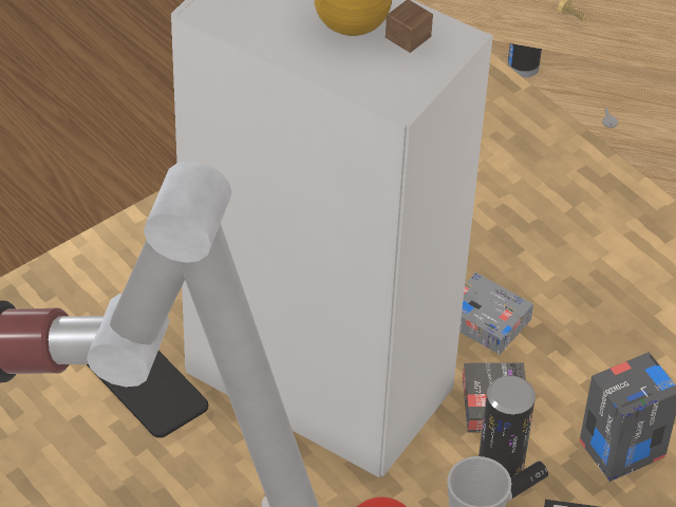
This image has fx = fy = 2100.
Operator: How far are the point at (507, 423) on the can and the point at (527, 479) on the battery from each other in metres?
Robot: 0.1 m
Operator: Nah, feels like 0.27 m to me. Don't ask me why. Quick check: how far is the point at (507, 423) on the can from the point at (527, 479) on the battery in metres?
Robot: 0.1 m
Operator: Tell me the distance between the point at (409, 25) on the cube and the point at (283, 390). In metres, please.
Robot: 0.54 m
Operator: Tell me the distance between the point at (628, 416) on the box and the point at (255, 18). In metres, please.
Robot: 0.62 m
